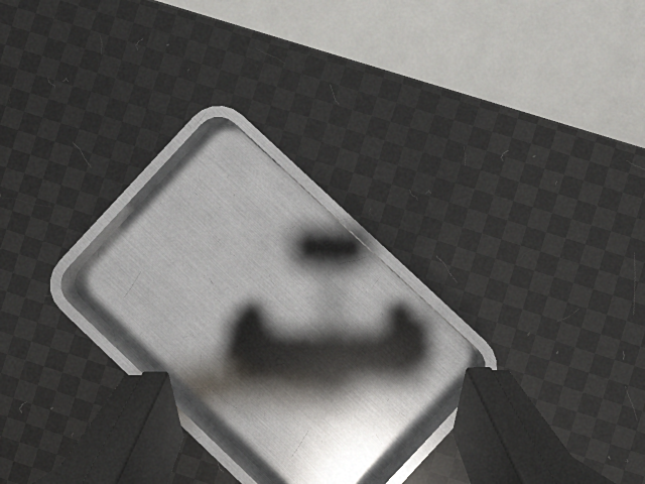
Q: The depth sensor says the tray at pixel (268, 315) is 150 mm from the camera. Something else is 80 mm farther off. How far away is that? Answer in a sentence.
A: Going by the figure you gave, it's 230 mm.
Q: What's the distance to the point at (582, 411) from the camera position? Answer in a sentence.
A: That's 150 mm.
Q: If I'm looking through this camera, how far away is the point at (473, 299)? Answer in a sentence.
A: The camera is 152 mm from the point at (473, 299).
